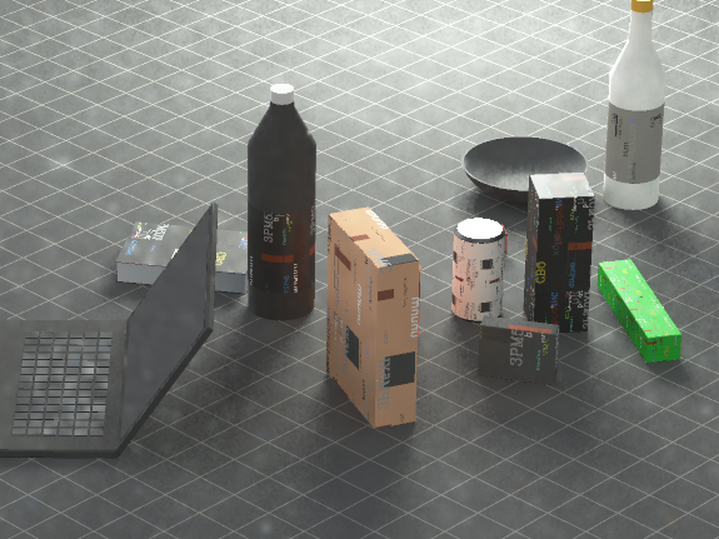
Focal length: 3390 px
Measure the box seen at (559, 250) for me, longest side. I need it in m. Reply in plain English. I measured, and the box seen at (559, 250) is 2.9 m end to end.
That 2.9 m doesn't fit this picture. I'd estimate 0.2 m.
